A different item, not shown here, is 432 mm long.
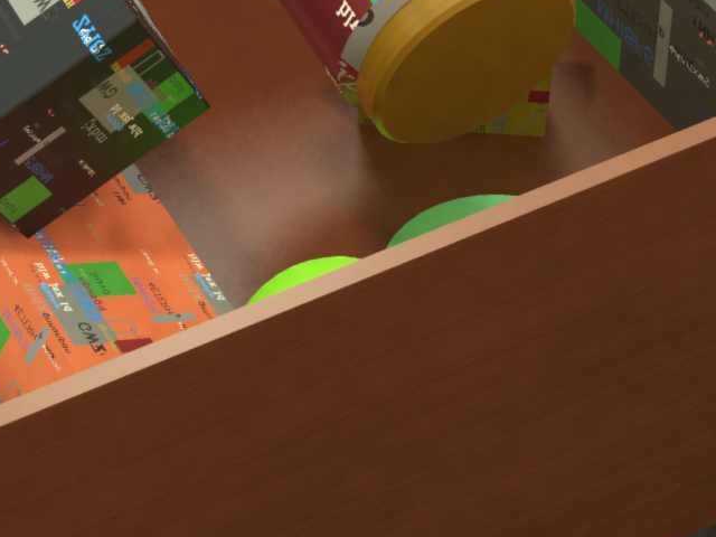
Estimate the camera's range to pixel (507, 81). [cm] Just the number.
93.6

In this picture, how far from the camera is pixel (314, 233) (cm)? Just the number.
112.3

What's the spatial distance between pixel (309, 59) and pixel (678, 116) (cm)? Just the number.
16.7

